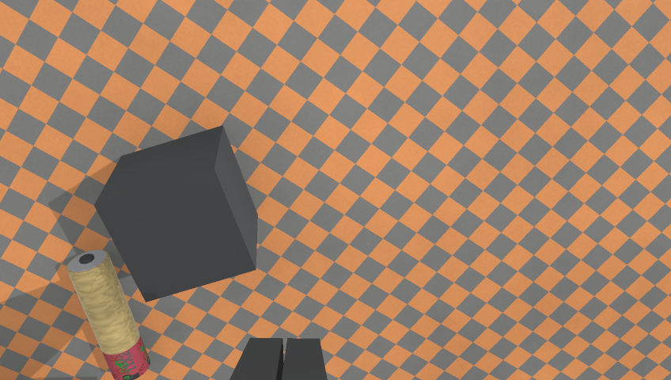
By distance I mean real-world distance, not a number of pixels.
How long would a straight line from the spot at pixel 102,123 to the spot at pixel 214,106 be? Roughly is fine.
0.04 meters.

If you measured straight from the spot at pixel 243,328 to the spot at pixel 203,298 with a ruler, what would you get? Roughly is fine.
0.02 meters.

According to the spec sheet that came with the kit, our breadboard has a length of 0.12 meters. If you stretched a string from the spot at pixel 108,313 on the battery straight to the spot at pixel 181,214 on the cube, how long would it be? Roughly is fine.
0.06 meters.

